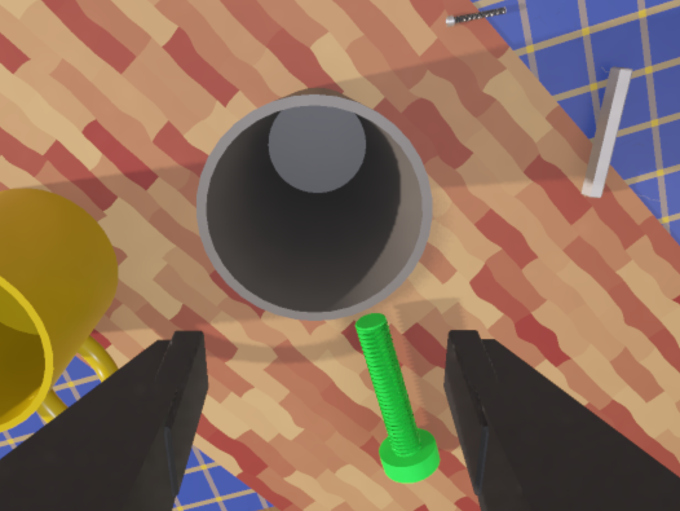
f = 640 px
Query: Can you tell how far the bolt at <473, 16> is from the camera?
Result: 270 mm
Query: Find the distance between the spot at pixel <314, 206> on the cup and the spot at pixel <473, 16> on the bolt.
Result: 104 mm
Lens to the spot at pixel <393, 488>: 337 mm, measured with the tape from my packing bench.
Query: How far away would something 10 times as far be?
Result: 3370 mm
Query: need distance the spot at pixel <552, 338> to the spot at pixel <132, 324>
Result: 199 mm
